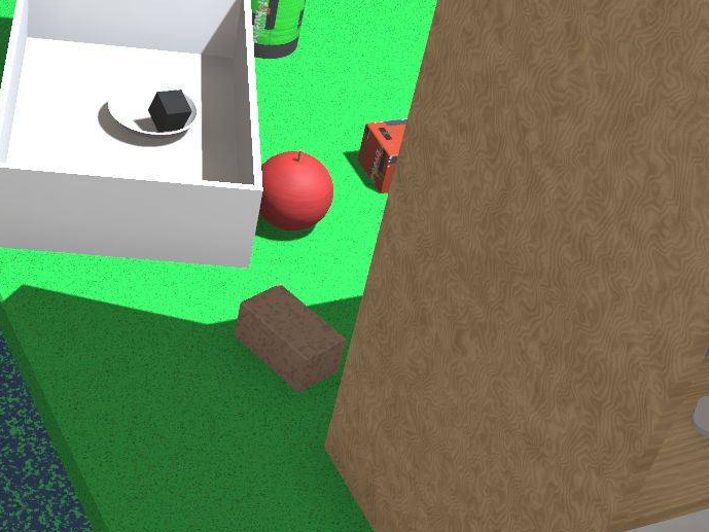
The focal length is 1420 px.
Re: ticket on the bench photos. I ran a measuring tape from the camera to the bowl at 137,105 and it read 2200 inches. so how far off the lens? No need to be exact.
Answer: About 48 inches, going by the photo. Is 2200 inches a typo?
